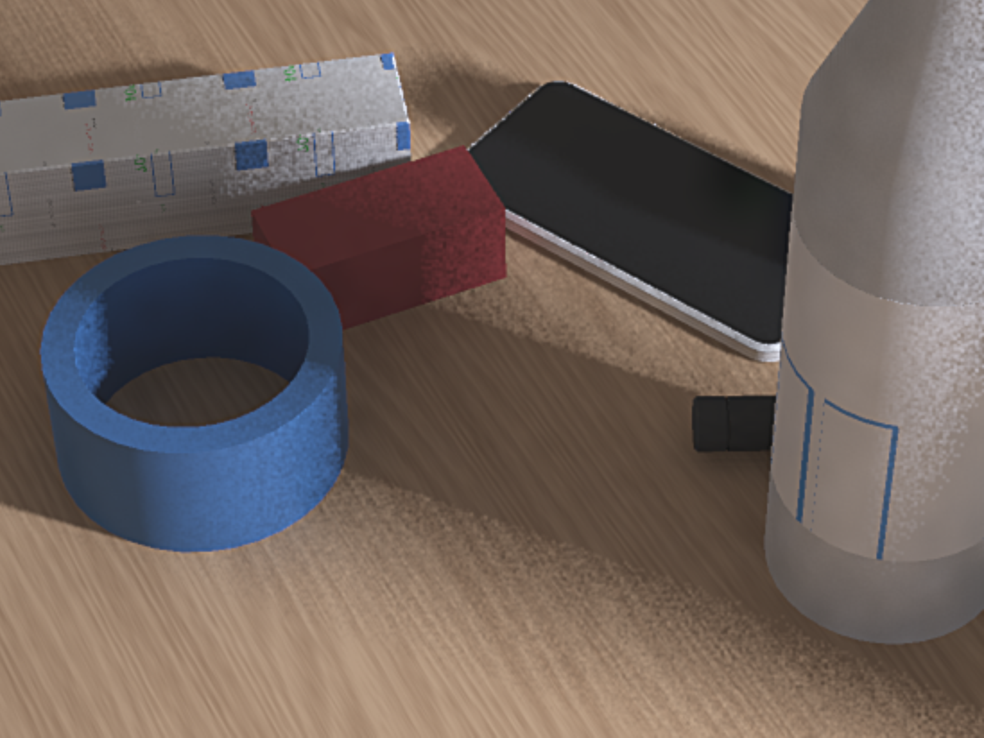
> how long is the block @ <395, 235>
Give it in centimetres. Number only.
7.1
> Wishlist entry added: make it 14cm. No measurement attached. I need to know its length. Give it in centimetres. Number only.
7.1
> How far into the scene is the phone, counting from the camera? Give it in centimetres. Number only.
107.9
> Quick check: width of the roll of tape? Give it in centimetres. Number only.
9.5
